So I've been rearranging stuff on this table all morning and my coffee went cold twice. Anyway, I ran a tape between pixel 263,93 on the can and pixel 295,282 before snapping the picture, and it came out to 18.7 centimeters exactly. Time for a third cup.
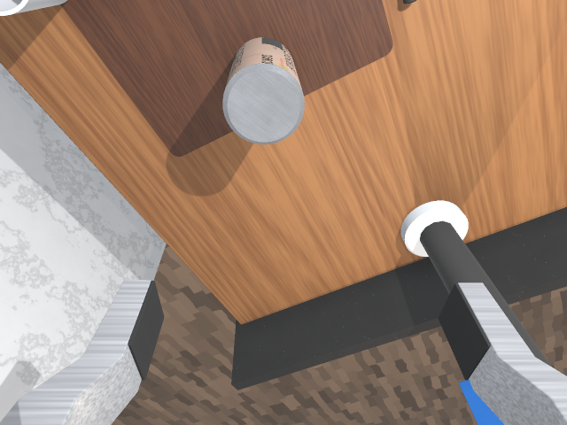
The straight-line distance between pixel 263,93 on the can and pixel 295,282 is 18.7 centimeters.
